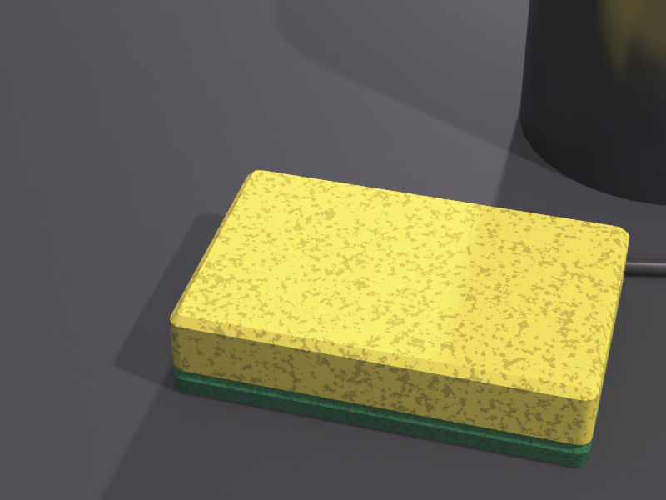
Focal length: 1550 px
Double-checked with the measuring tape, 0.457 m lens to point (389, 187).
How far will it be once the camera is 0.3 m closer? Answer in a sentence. That would be 0.157 m.
